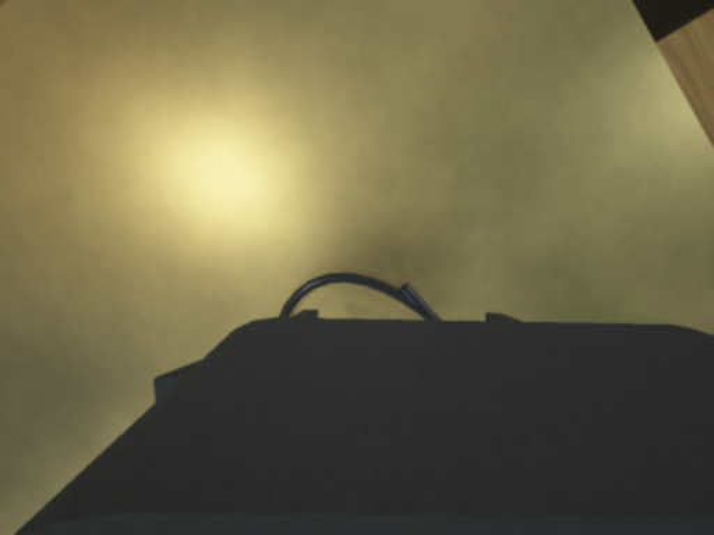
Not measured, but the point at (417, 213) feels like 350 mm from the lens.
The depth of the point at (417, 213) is 186 mm.
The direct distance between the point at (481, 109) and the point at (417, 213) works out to 71 mm.
